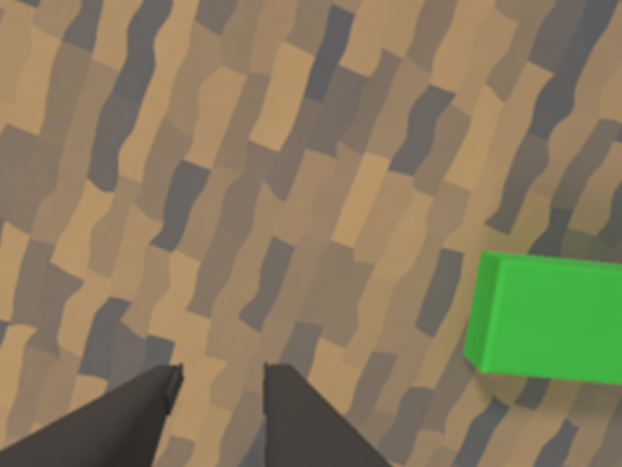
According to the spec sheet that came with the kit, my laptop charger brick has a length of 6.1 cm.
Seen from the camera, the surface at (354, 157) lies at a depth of 15.9 cm.
